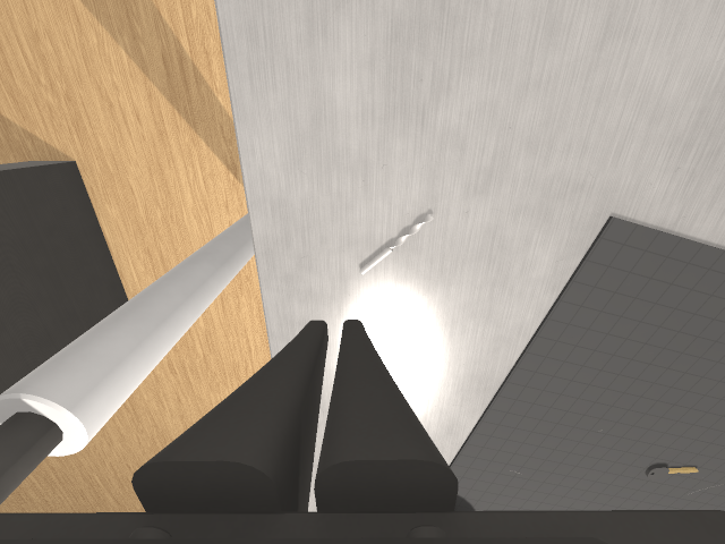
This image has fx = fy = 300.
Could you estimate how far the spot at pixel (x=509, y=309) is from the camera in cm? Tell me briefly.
Roughly 25.5 cm.
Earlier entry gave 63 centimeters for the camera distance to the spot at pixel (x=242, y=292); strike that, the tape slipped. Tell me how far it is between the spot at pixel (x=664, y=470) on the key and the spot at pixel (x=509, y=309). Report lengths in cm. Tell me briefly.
I get 29 cm.
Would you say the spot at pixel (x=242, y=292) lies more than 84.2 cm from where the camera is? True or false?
True.
